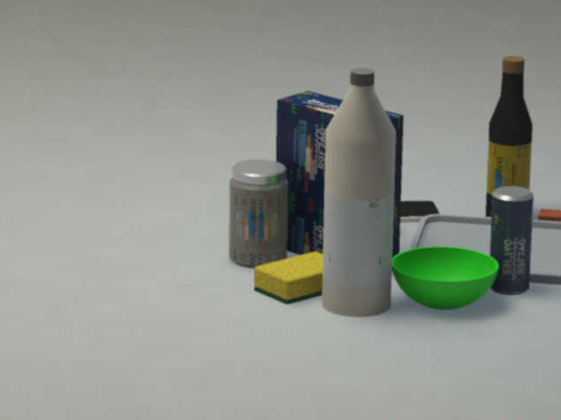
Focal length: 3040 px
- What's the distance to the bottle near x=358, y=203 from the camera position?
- Roughly 3.8 meters.
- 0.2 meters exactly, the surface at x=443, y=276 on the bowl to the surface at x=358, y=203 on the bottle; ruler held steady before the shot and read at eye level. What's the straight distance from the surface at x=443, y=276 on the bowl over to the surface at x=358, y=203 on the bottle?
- It comes to 0.2 meters.
